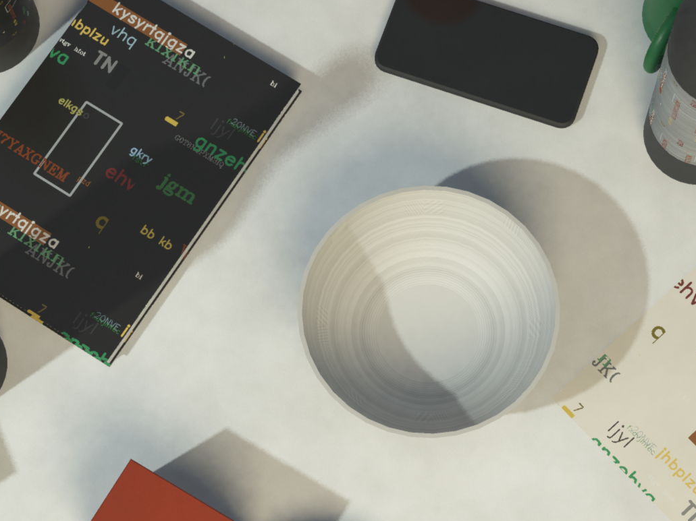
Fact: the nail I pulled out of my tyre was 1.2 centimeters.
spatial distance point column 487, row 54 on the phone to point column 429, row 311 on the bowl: 20 centimeters
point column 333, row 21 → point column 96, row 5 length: 17 centimeters
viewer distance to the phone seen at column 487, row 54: 153 centimeters
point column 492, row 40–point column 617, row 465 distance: 32 centimeters
